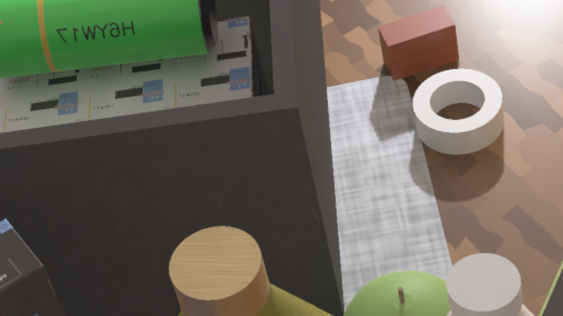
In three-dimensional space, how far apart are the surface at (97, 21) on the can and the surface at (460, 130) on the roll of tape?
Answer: 218 millimeters
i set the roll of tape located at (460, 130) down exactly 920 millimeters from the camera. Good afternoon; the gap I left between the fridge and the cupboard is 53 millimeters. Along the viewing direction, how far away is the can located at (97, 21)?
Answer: 903 millimeters.
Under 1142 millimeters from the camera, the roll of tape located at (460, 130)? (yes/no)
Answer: yes
